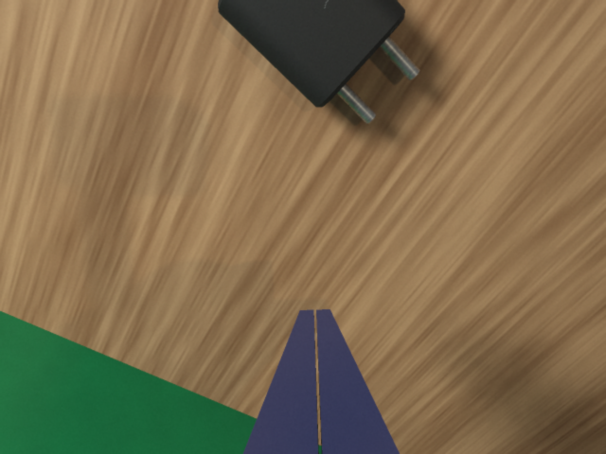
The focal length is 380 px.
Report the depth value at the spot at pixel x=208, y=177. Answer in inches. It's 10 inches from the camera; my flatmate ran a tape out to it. The answer is 10 inches.
